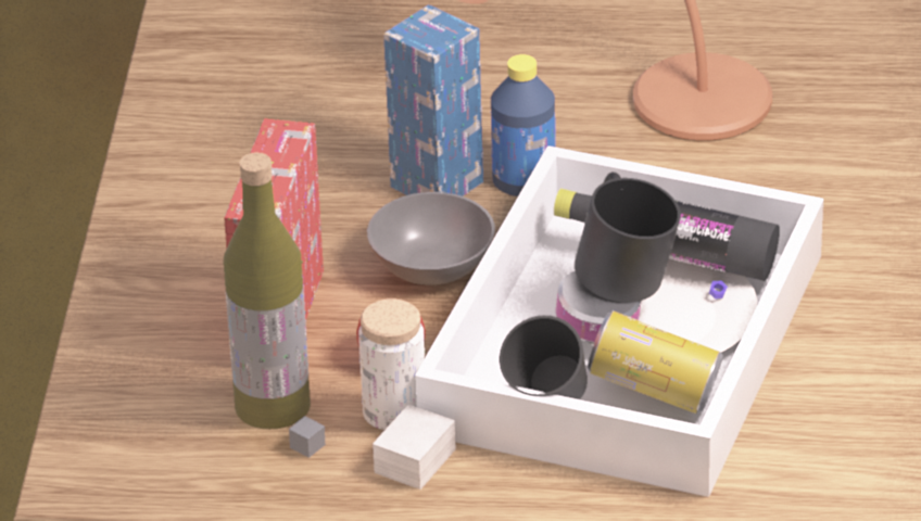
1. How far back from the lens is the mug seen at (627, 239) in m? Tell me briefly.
Maybe 3.78 m.
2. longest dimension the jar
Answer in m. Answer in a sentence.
That's around 0.12 m.
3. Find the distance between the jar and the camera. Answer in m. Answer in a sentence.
I'd estimate 3.71 m.
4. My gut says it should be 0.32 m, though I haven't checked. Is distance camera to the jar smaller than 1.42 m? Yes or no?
No.
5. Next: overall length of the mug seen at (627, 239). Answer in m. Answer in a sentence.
It's about 0.13 m long.
